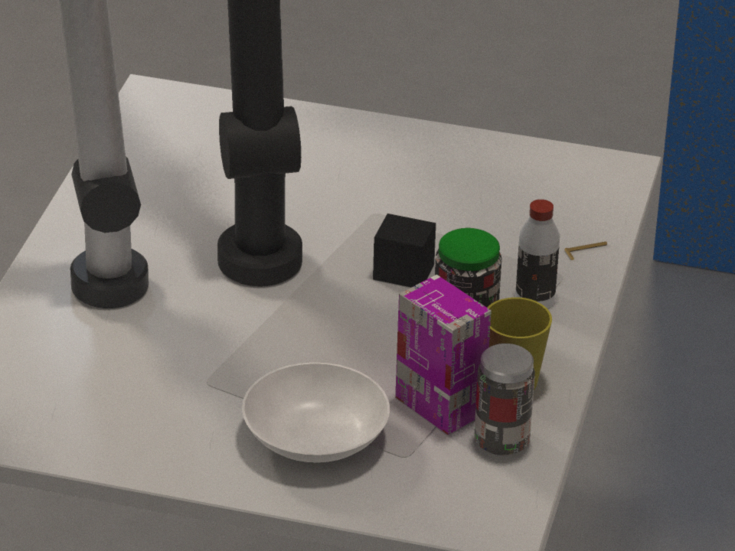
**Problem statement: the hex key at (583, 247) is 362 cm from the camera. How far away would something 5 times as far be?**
1810 cm

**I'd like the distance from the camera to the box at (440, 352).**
~324 cm

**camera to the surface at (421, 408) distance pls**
~332 cm

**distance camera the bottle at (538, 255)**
~346 cm

